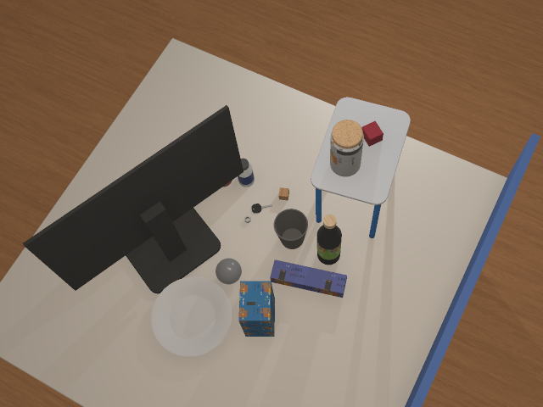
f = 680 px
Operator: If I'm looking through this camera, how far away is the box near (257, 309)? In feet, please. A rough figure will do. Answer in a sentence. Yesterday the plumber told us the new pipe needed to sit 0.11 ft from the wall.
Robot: Measured from the camera, the box near (257, 309) is 5 ft away.
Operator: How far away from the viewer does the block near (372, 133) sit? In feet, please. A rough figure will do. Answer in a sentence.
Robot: The block near (372, 133) has a depth from the camera of 5 ft.
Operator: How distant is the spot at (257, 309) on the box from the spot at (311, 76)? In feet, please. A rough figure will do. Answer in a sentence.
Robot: Going straight from the spot at (257, 309) on the box to the spot at (311, 76) covers 5 ft.
